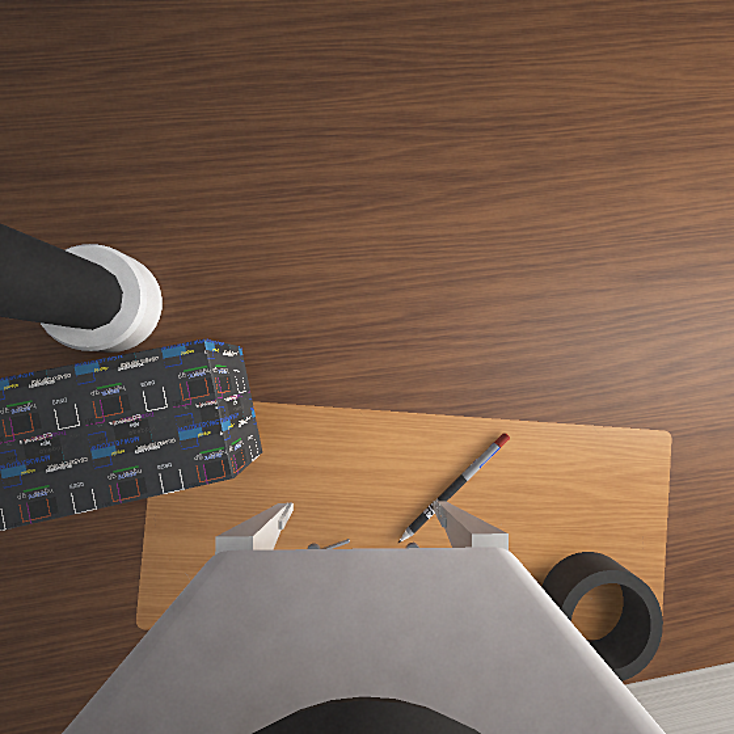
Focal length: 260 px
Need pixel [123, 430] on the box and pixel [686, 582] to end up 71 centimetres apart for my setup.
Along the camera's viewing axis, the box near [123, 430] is 18 centimetres out.
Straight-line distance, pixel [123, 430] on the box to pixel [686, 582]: 52 centimetres.
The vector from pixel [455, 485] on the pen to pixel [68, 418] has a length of 30 centimetres.
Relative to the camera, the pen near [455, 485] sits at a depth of 24 centimetres.
